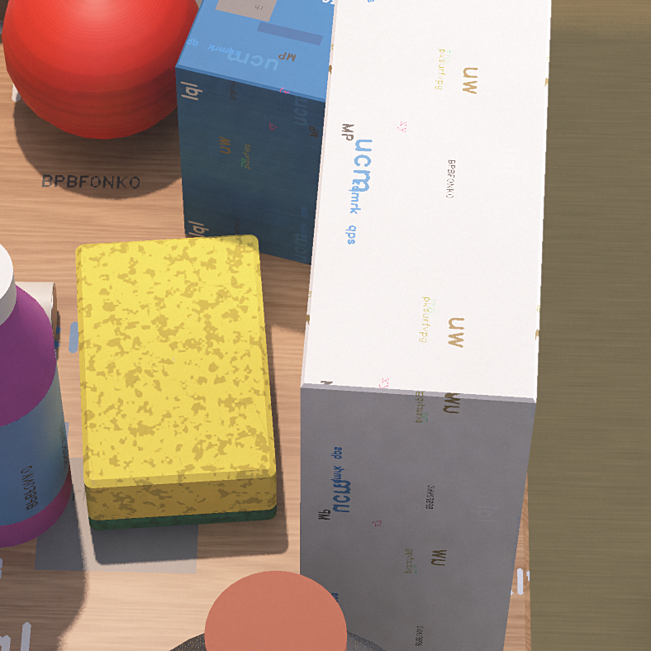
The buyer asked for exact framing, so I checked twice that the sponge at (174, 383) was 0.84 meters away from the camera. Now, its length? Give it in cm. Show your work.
Distance from the camera = 84.0 cm (as stated)
Edge pixels: (165, 240), (182, 524)
Apparent span = sqrt((182 - 165)**2 + (524 - 240)**2) = 285 px
Focal length ~ 2880 px
Actual span = distance from the camera * apparent span / focal length = 84.0 * 285 / 2880 = 8.3 cm
